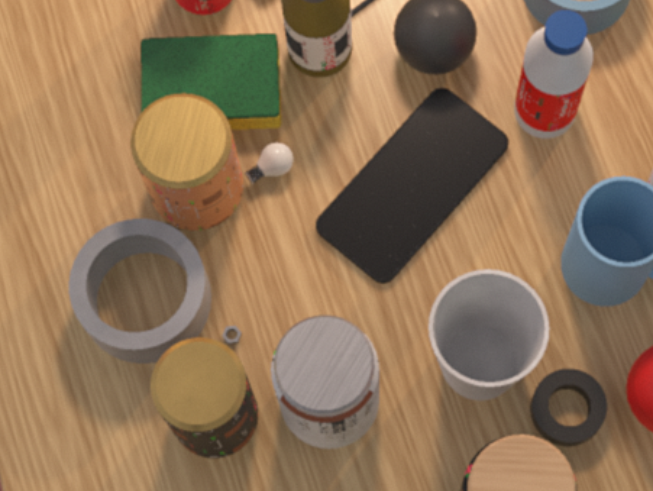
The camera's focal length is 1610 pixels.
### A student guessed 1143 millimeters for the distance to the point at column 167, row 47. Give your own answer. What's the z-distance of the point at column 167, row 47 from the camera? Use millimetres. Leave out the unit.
1285

